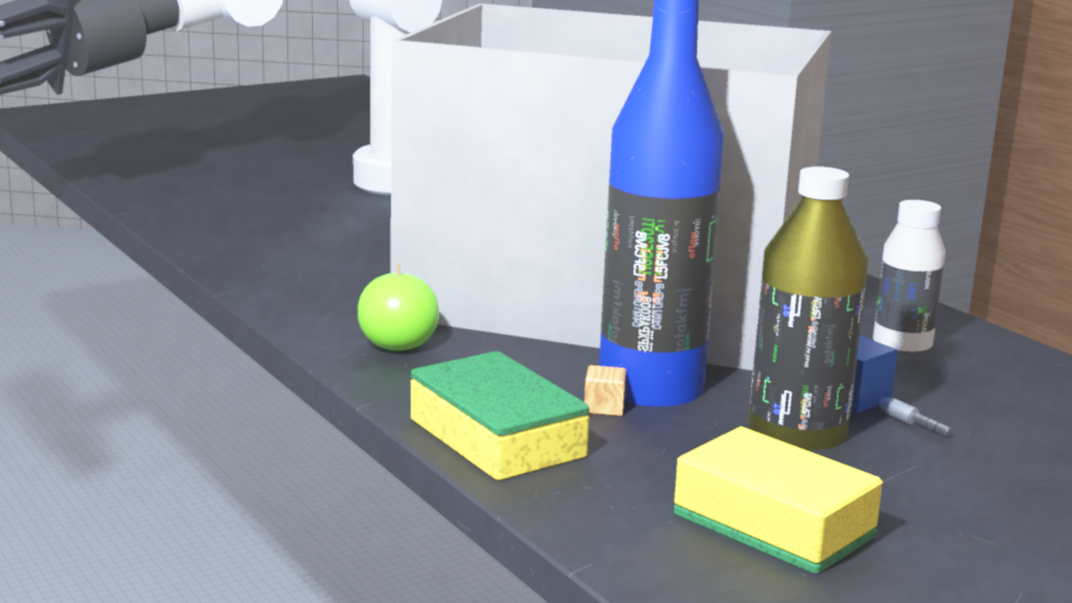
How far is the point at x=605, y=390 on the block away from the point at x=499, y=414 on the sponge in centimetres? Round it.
11 cm

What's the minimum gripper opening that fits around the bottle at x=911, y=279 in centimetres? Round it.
5 cm

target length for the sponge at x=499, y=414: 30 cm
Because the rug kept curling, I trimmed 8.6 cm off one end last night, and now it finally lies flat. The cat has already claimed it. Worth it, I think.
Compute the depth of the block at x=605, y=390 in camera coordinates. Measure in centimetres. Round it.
103 cm

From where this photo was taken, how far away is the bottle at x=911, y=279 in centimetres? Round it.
114 cm

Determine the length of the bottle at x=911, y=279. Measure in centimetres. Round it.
12 cm

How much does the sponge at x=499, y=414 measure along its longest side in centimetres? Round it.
12 cm

